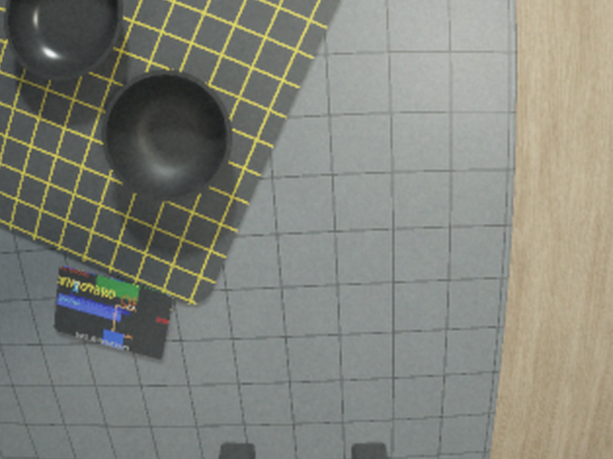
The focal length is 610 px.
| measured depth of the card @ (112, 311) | 416 mm |
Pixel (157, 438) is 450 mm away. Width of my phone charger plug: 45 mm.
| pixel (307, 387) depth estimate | 431 mm |
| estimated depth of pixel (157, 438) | 450 mm |
